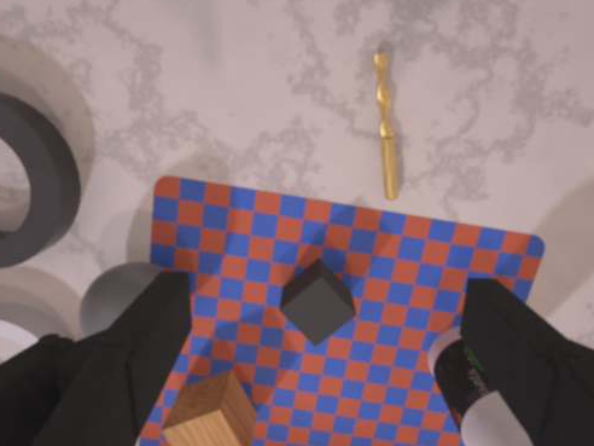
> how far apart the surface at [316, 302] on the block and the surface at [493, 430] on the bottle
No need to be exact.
About 12 centimetres
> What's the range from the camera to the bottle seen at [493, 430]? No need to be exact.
About 22 centimetres
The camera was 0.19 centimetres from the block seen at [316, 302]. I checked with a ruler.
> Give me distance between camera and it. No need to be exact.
I think there's been a mix-up: it looks like 26 centimetres, not 0.19 centimetres.
